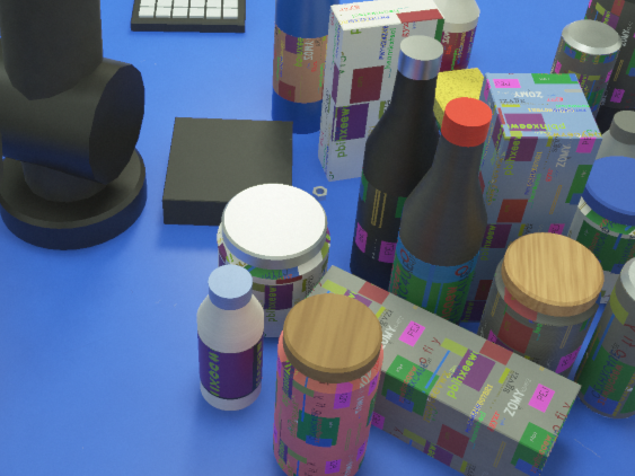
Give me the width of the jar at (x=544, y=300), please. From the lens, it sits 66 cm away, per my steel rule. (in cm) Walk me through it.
Depth ≈ 66.0 cm (as stated)
Opposite edges: (494, 275), (592, 318)
Apparent size = √((592 - 494)² + (318 - 275)²) = 107 px
Focal length ≈ 920 px
Real size = depth · apparent size / focal length = 66.0 · 107 / 920 = 7.7 cm
